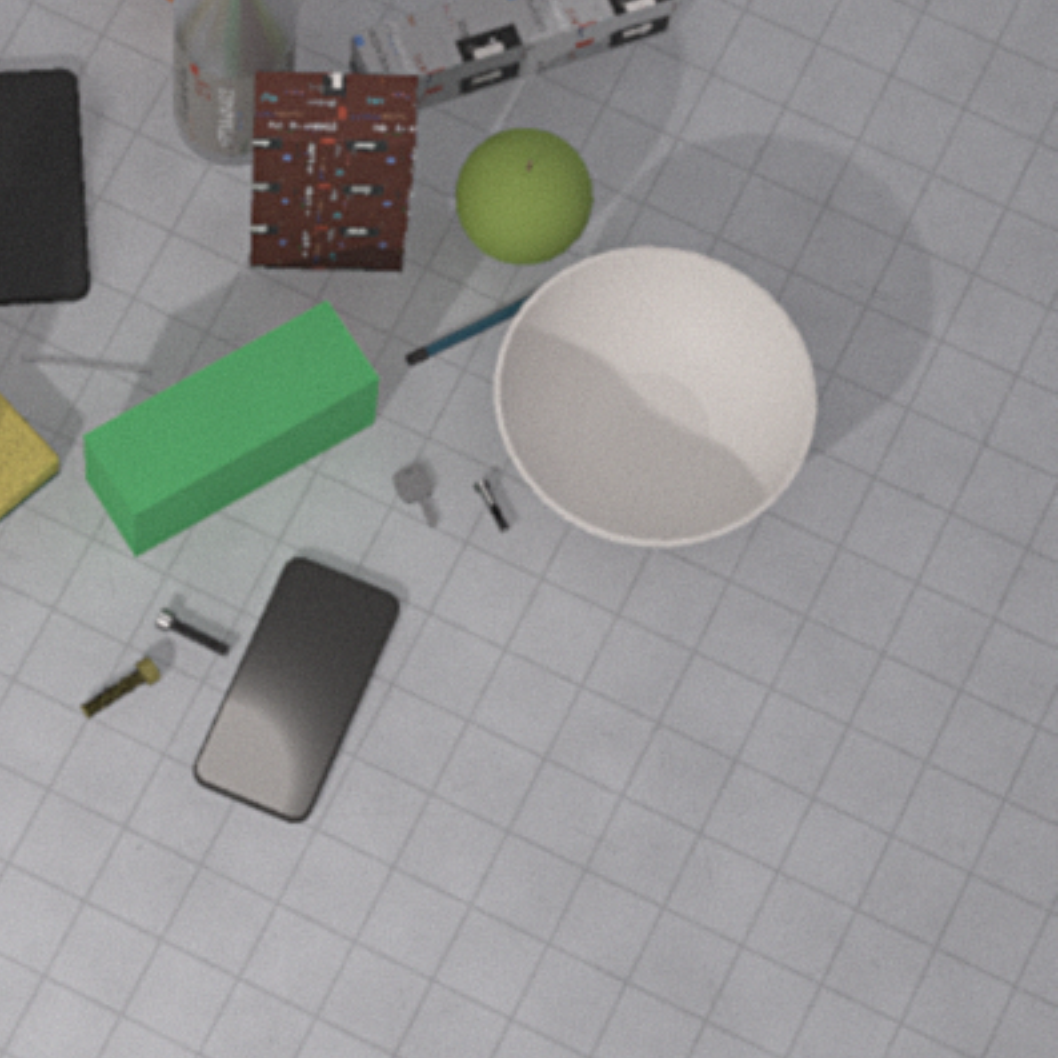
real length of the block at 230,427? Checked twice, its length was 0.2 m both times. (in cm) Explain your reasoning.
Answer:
Physical size = 20.0 cm (given)
There's nothing to calculate: the length is 20.0 cm.
